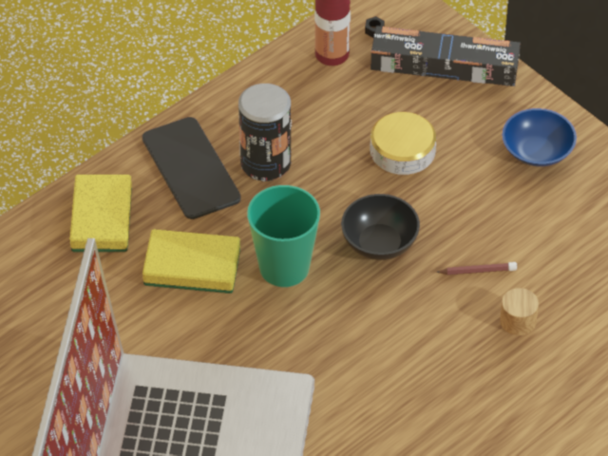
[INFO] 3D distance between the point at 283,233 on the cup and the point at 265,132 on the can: 0.13 m
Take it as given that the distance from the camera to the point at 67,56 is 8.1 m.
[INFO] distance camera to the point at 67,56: 8.1 m
